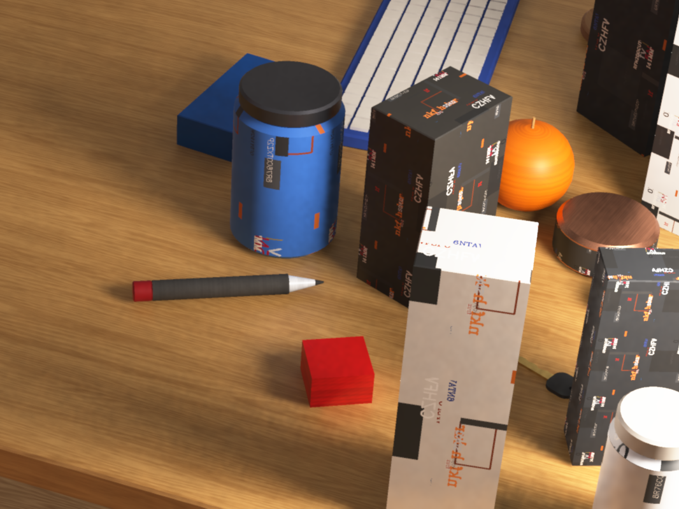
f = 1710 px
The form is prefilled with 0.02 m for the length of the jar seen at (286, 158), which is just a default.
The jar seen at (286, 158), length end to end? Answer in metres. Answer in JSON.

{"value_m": 0.16}

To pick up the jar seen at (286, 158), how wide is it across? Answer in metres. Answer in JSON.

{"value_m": 0.08}

